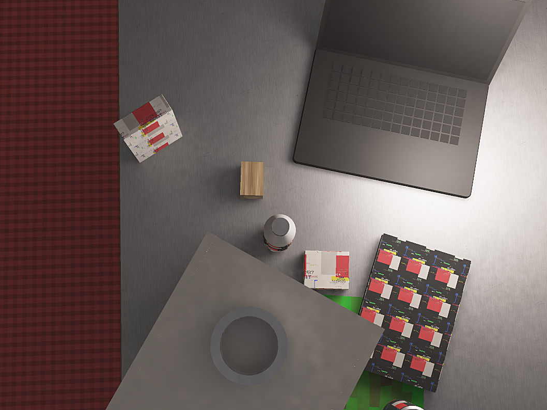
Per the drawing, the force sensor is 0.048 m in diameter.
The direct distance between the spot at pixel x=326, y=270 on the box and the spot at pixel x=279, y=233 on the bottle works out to 0.165 m.
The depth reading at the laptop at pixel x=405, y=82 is 1.429 m.
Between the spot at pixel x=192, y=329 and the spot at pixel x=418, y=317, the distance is 0.507 m.
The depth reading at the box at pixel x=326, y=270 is 1.351 m.
